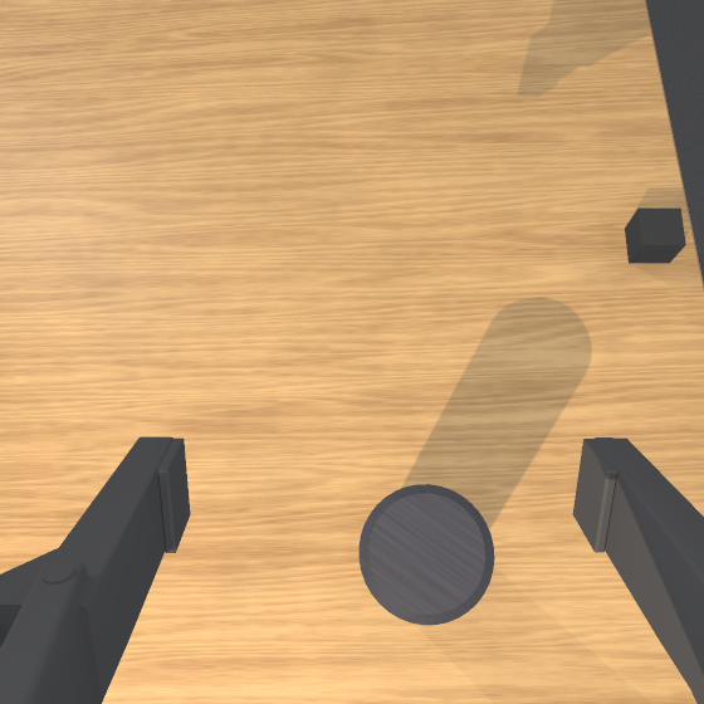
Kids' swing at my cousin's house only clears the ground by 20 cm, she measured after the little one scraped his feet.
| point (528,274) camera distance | 43 cm |
